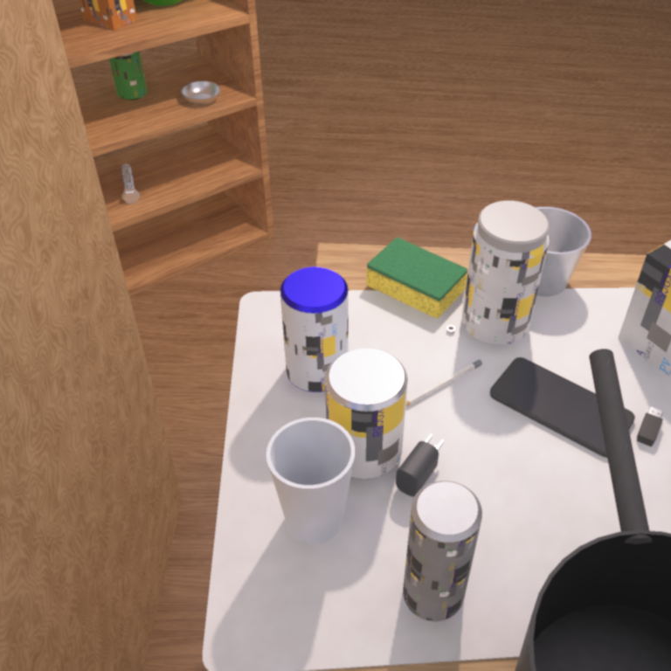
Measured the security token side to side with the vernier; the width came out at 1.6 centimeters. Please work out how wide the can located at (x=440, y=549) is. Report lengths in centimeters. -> 5 centimeters
